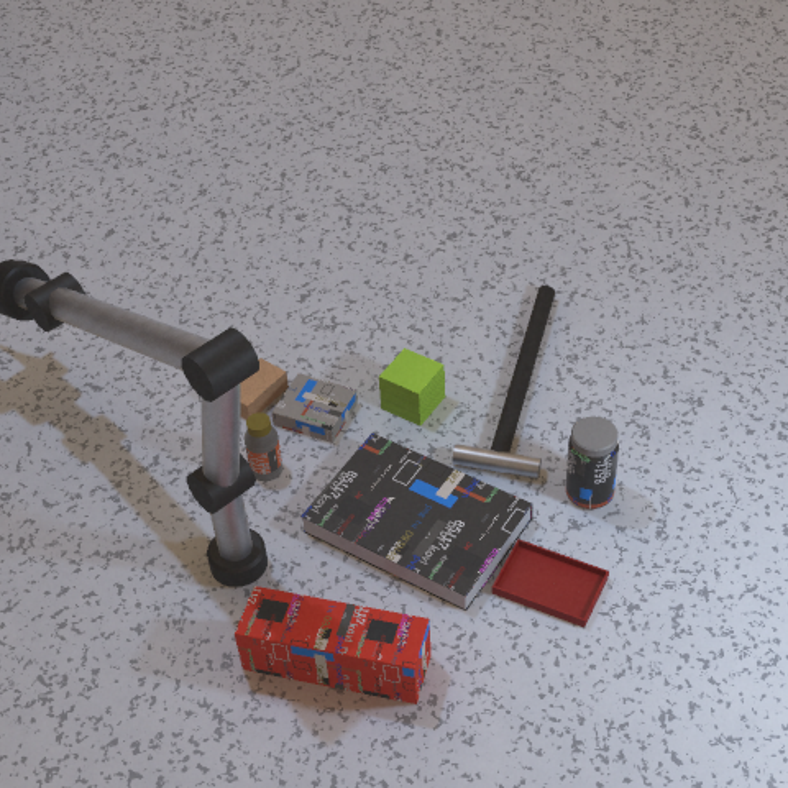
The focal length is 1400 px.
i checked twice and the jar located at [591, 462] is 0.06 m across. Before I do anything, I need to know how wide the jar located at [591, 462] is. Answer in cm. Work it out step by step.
Physical size ~ 6.0 cm (as stated)
Answer: 6.0 cm
